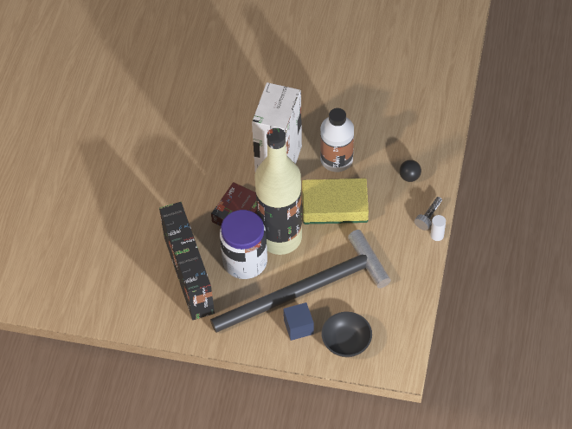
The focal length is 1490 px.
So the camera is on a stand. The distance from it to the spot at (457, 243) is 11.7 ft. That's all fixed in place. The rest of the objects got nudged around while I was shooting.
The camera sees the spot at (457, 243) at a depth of 11.7 ft.
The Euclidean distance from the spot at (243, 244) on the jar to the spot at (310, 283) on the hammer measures 0.5 ft.
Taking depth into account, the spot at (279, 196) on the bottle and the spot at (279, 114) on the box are 0.6 ft apart.
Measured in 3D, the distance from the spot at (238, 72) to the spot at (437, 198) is 1.5 ft.
